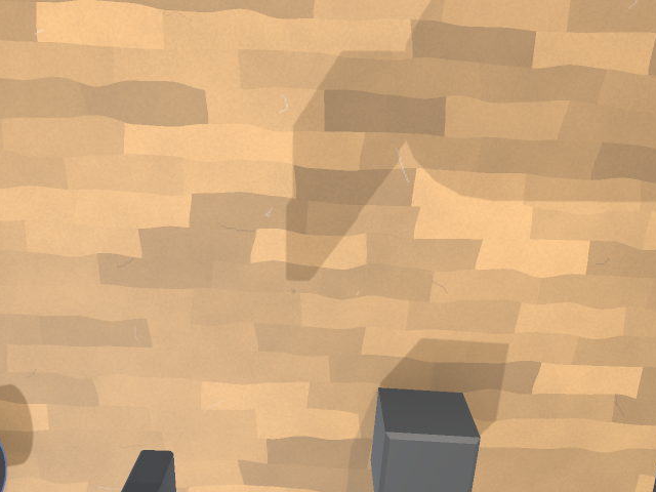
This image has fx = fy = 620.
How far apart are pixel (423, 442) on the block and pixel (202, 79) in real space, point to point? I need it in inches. 4.7 inches
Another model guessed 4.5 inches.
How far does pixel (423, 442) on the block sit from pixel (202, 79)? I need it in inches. 4.7 inches
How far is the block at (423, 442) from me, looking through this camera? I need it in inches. 6.9 inches
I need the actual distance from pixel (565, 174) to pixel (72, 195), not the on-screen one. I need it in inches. 5.7 inches
